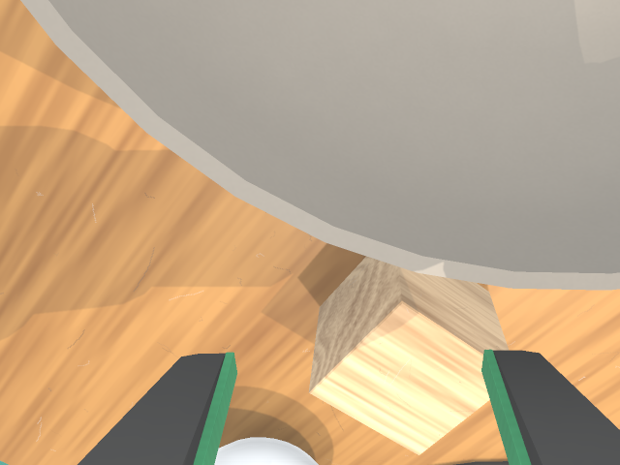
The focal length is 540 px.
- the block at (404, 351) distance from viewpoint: 12.6 centimetres
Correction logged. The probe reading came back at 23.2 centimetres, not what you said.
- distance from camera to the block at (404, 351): 23.2 centimetres
